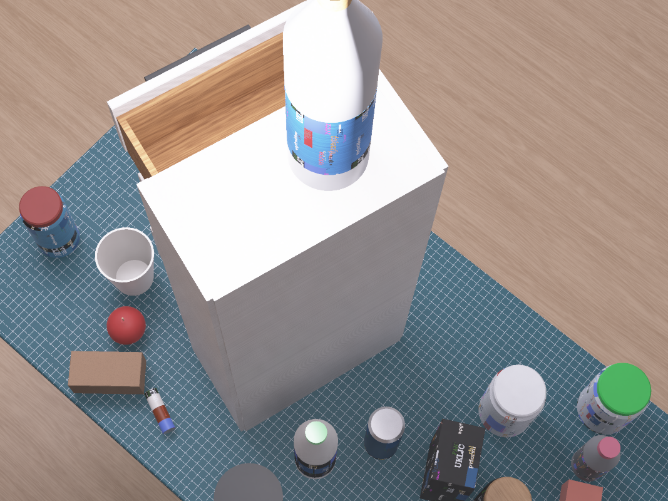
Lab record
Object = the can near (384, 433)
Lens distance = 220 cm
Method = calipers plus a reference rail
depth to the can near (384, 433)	220 cm
